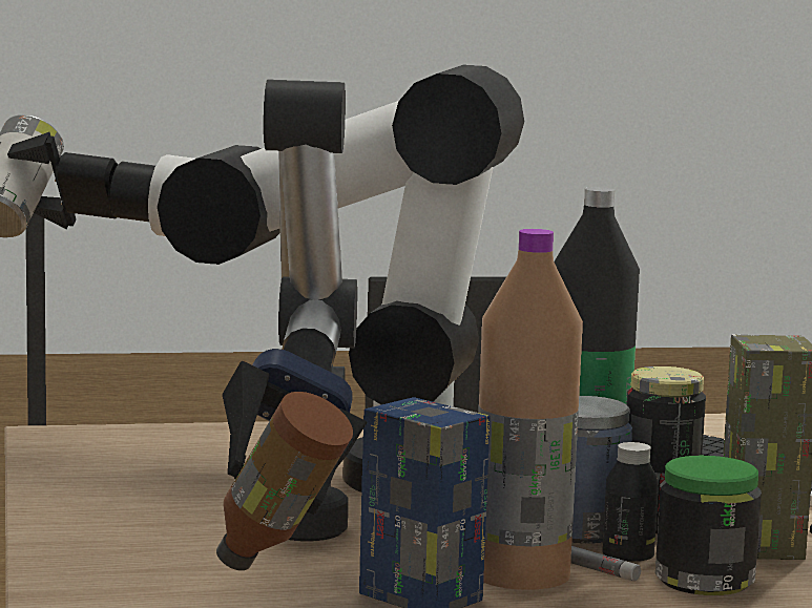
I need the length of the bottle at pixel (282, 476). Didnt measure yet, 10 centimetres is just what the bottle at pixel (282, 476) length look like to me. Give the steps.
Depth ≈ 160.7 cm
Endpoints: (228, 566), (327, 401)
Size in pixels = √((327 - 228)² + (566 - 401)²) = 192 px
Focal length ≈ 2100 px
Real size = depth · size in pixels / focal length = 160.7 · 192 / 2100 = 14.7 cm
